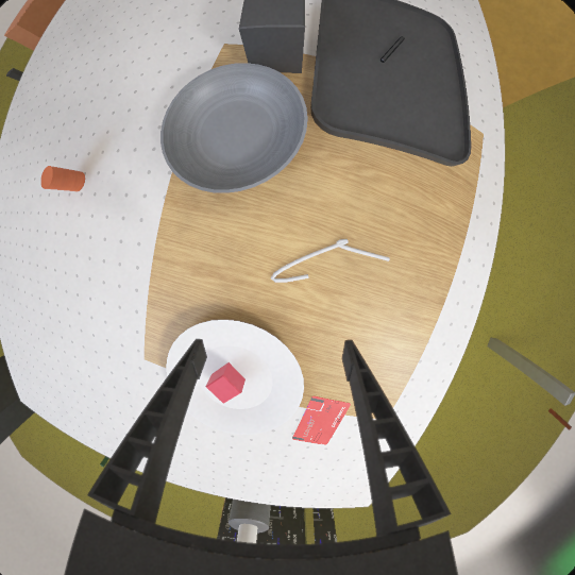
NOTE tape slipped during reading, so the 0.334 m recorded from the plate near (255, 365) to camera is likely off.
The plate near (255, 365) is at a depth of 0.275 m.
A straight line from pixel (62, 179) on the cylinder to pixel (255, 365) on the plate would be 0.326 m long.
